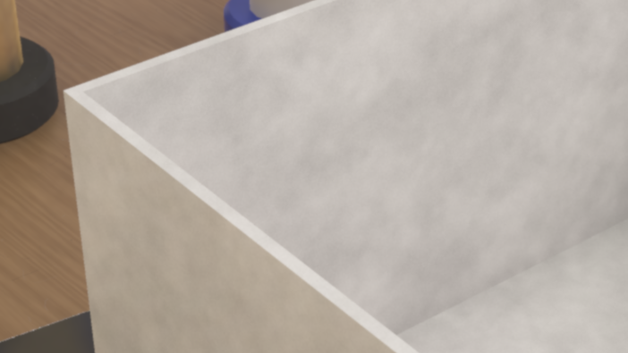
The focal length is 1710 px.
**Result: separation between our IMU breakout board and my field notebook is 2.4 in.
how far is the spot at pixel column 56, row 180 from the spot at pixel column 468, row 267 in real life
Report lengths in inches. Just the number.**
11.1

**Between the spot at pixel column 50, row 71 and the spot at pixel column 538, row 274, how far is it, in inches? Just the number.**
14.1

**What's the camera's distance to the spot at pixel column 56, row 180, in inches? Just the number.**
42.3

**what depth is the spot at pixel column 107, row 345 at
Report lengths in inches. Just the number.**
31.1

